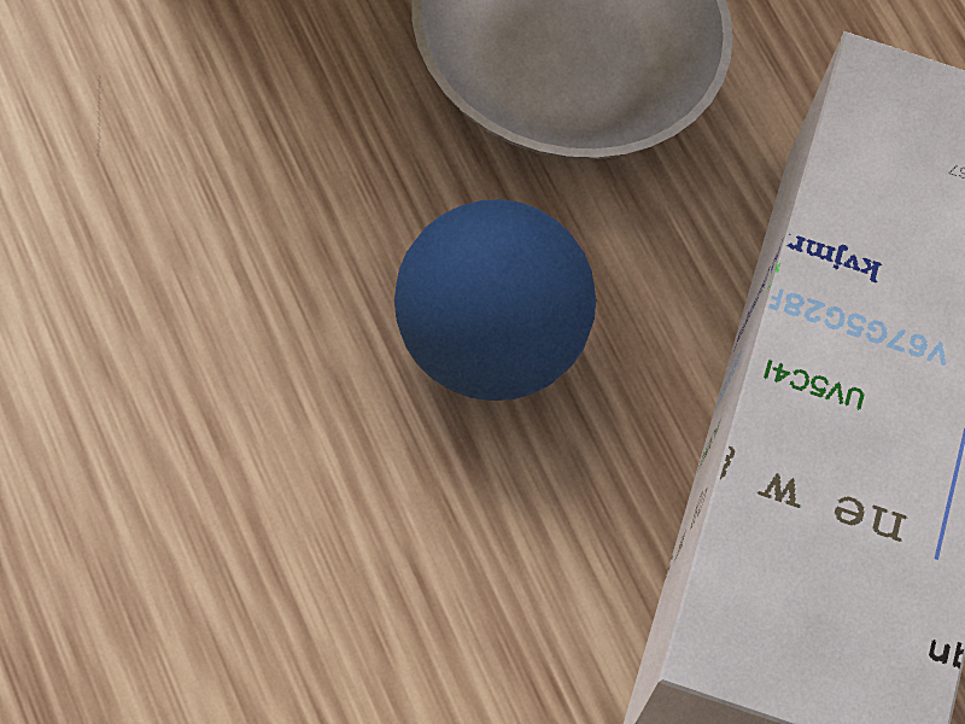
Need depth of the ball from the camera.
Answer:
The distance from the camera to the ball is 0.64m.
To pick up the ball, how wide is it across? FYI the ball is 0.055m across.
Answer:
The ball measures 0.055m across.
